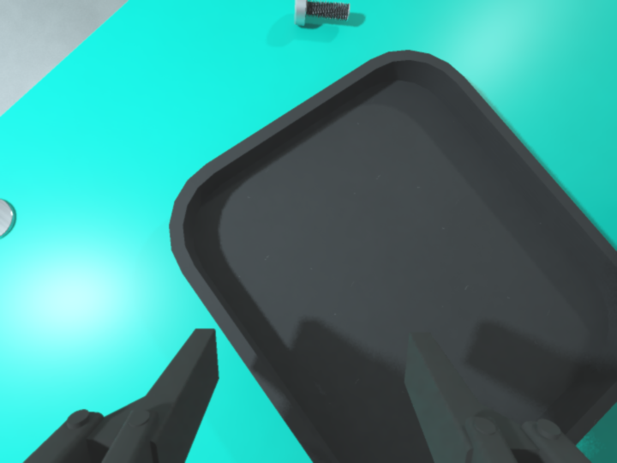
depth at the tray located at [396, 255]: 19 centimetres
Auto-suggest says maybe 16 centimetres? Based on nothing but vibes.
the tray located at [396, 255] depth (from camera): 19 centimetres
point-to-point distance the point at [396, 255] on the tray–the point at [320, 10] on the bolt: 16 centimetres
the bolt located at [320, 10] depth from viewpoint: 20 centimetres
